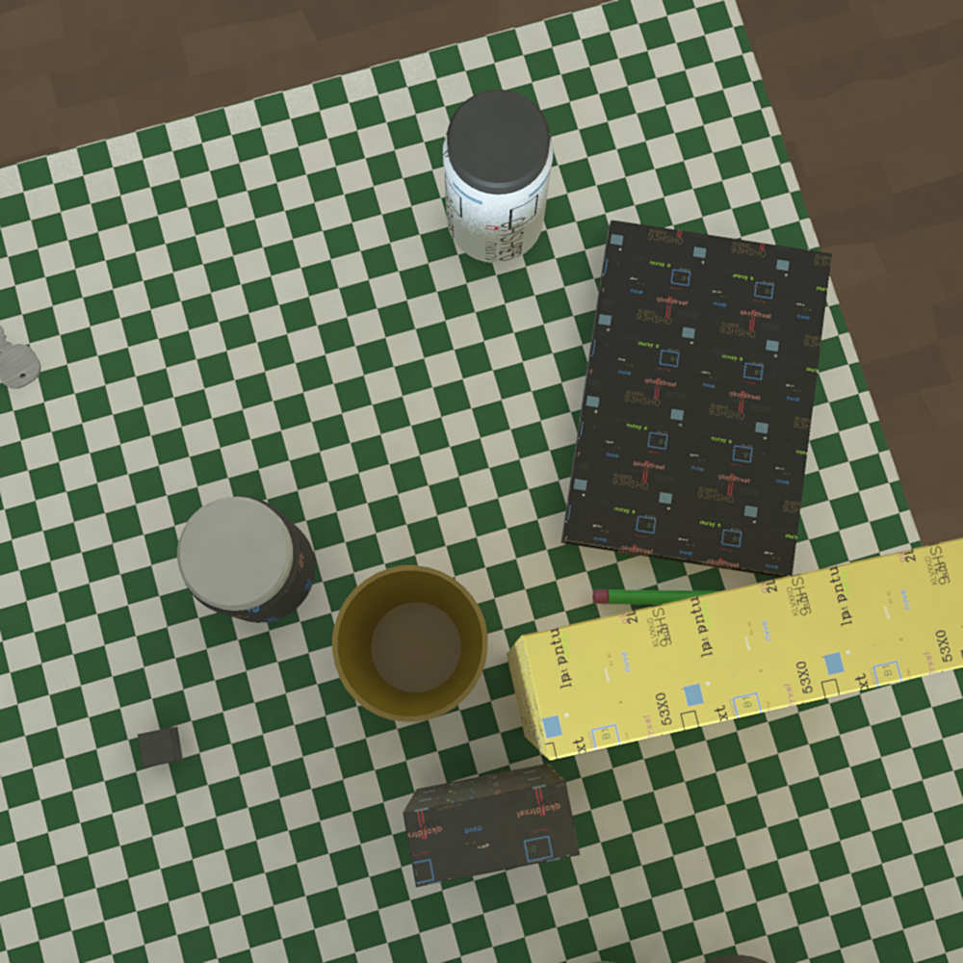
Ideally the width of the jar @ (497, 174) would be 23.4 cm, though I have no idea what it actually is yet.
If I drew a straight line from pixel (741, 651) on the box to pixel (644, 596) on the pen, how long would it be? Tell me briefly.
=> roughly 28.3 cm
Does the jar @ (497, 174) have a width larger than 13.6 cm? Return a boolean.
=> False
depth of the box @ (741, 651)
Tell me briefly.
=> About 57.3 cm.
